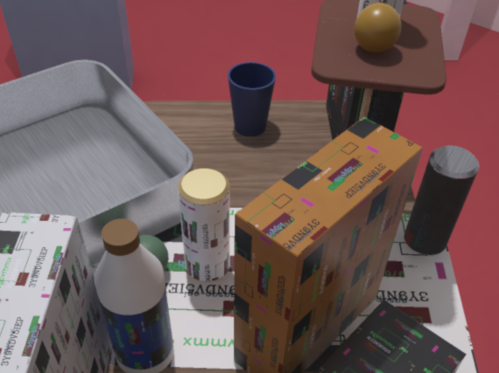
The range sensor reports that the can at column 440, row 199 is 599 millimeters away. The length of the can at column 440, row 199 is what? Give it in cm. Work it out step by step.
Depth = 59.9 cm, as given
Edges: (416, 252), (460, 148)
Size in pixels = sqrt((460 - 416)**2 + (252 - 148)**2) = 113 px
Focal length ~ 600 px
Physical size = depth * size in pixels / focal length = 59.9 * 113 / 600 = 11.3 cm
